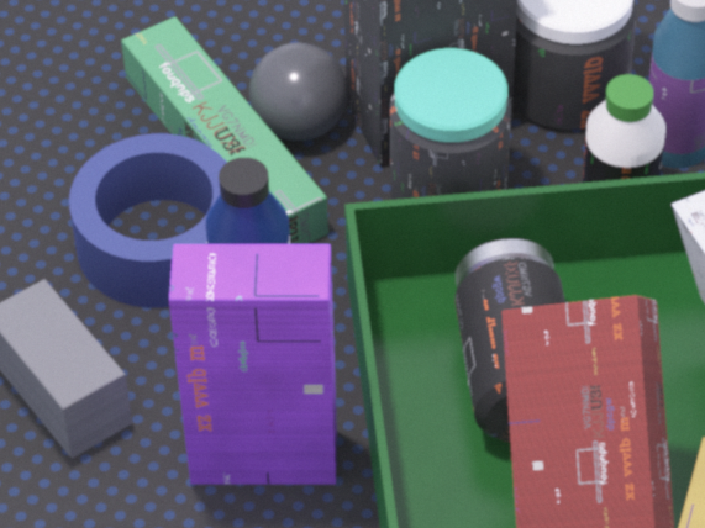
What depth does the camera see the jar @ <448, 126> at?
Roughly 1.54 m.
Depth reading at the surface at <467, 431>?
Roughly 1.51 m.
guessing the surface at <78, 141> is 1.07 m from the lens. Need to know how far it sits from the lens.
Roughly 1.68 m.
